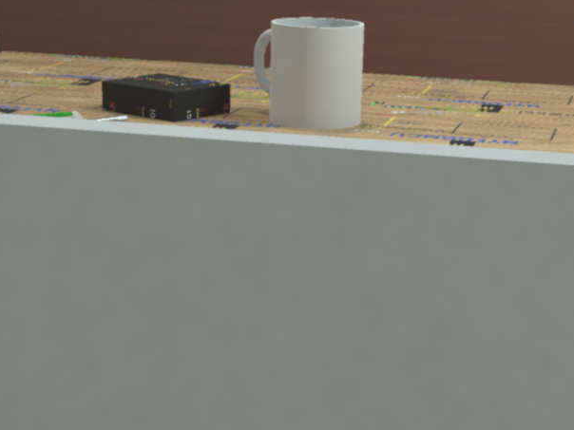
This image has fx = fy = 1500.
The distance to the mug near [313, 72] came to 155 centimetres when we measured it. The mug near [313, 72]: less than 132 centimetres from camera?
no

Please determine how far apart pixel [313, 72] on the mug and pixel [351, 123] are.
roughly 7 centimetres

